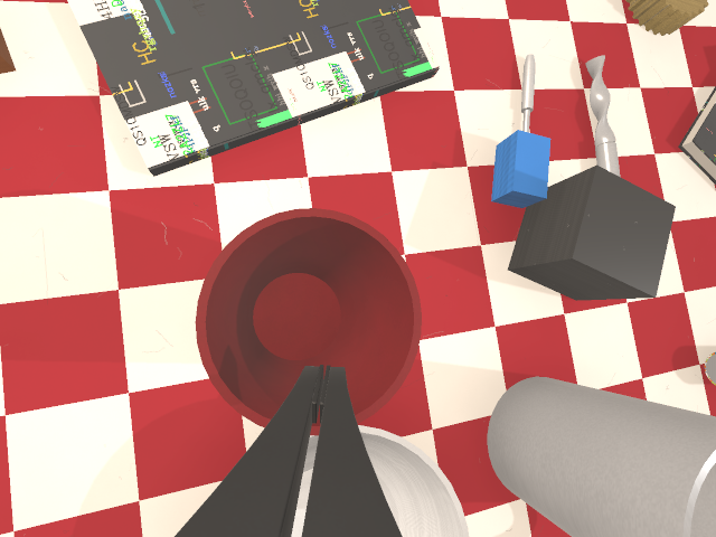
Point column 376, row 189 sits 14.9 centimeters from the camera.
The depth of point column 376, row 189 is 14.9 centimeters.
